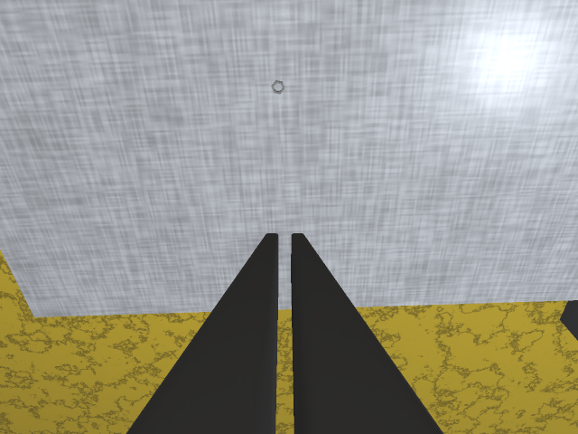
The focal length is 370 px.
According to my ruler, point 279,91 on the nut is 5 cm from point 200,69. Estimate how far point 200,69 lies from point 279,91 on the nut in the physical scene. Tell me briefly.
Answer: According to the information above, 5 cm.
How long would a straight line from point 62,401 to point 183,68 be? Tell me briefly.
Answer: It comes to 146.6 cm.
